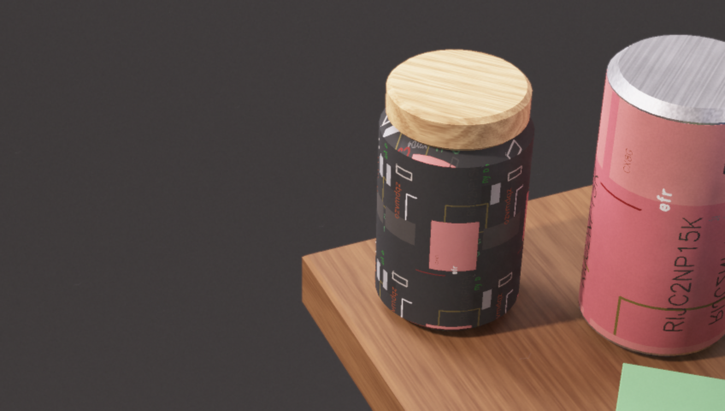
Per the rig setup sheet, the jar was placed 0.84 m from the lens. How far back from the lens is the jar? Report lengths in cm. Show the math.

Depth ≈ 84.0 cm, as given
So the depth is 84.0 cm.
